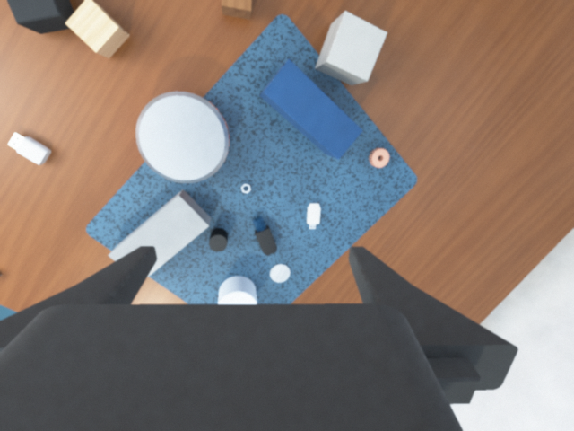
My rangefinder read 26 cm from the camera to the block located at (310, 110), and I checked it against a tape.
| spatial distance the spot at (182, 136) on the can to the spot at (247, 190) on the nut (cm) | 8.3 |
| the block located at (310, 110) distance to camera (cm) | 26 |
